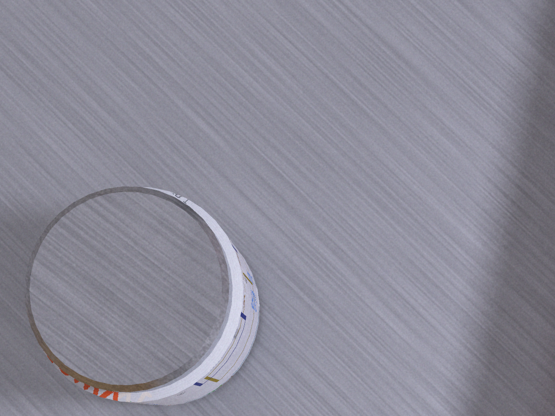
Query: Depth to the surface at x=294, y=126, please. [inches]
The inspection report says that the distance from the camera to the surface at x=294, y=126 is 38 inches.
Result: 38 inches
